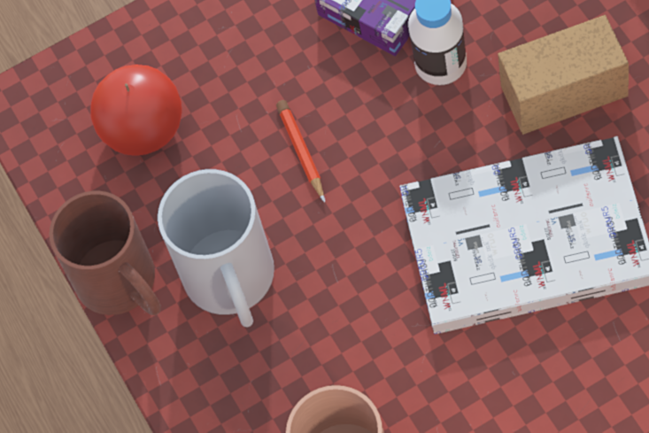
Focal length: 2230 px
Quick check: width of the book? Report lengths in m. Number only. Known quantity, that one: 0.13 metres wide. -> 0.13
